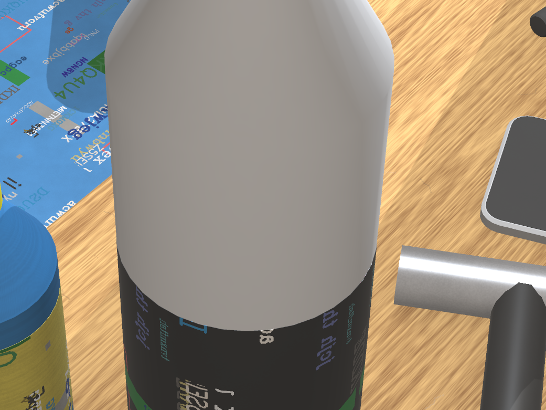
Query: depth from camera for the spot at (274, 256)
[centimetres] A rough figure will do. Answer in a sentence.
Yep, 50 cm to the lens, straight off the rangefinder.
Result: The depth is 50 cm.
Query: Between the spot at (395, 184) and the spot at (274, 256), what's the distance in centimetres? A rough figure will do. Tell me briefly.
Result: 29 cm
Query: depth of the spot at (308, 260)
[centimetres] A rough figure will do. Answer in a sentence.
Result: The camera is 51 cm from the spot at (308, 260).
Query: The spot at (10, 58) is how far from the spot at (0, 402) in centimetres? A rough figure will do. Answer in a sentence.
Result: I get 135 cm.
